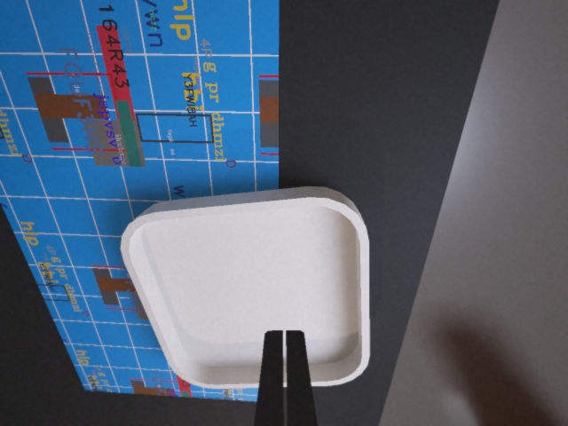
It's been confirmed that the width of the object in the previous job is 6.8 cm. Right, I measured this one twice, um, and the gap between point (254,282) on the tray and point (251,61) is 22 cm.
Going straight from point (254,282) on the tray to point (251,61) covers 22 cm.
